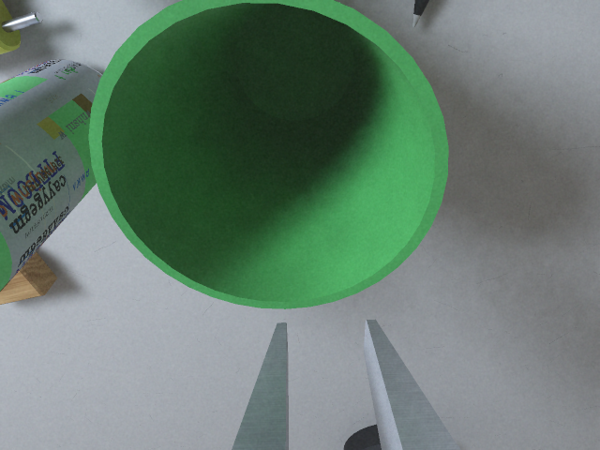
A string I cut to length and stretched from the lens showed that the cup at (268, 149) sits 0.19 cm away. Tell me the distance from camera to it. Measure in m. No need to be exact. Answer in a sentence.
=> It looks closer to 0.19 m, so I'd double-check that 0.19 cm.
